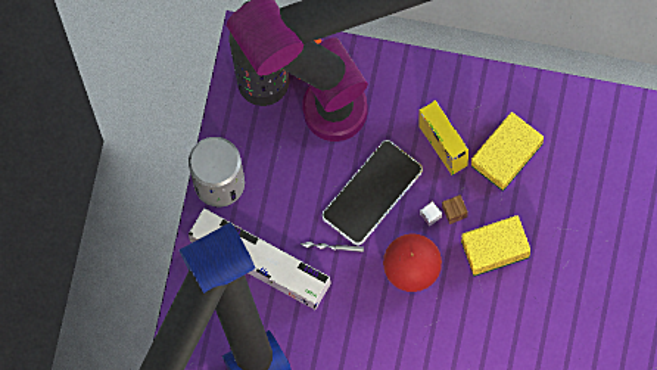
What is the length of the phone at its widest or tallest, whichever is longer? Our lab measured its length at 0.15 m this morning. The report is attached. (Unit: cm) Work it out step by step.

Physical size: about 15.0 cm (from the question)
No estimate is needed, so the answer is 15.0 cm.
